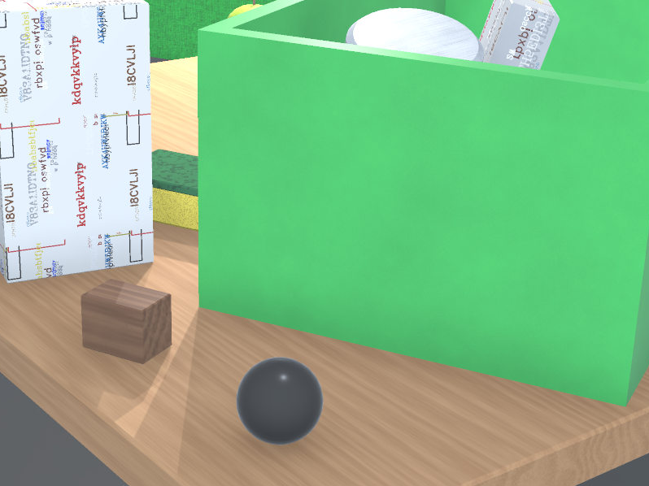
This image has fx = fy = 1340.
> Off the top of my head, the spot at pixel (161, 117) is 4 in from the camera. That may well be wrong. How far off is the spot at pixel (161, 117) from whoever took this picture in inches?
46 in
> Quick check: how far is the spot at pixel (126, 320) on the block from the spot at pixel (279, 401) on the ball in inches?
5 in
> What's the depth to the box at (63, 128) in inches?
32 in
